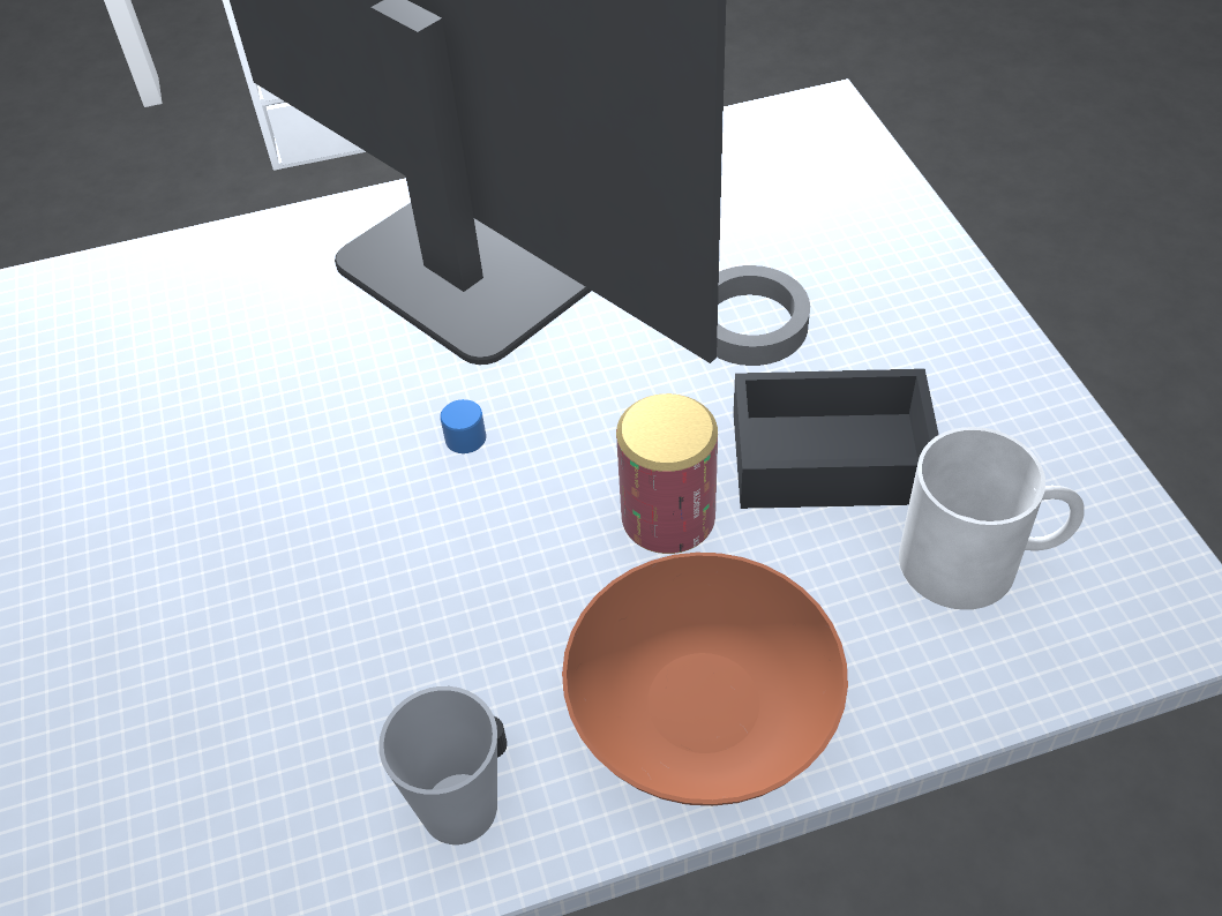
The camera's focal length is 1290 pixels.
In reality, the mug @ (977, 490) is 13.1 cm wide.
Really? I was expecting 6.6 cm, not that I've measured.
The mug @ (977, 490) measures 13.1 cm across.
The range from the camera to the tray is 106.5 cm.
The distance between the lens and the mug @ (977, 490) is 97.6 cm.
